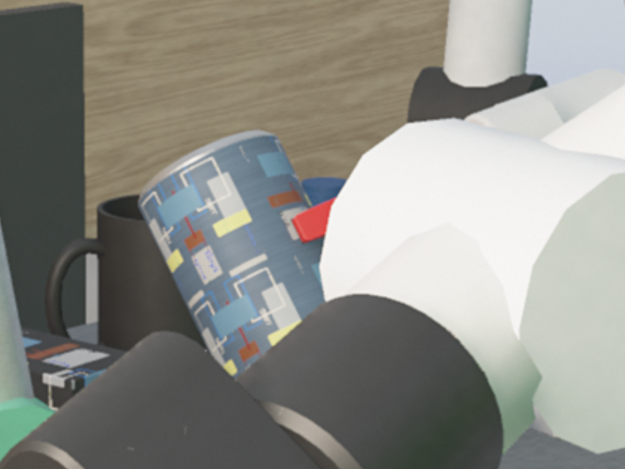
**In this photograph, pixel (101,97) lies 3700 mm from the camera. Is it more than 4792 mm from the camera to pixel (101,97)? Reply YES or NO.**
NO

